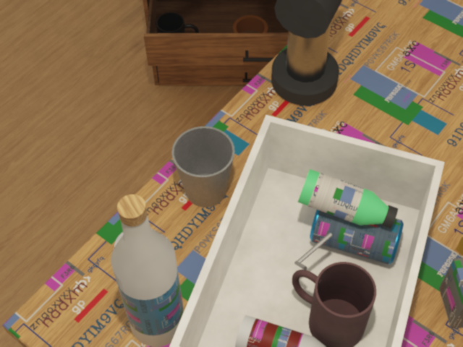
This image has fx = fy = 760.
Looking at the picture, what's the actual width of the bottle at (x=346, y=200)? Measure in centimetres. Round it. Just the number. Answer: 5
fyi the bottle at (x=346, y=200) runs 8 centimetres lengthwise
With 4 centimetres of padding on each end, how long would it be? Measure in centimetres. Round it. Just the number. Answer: 16
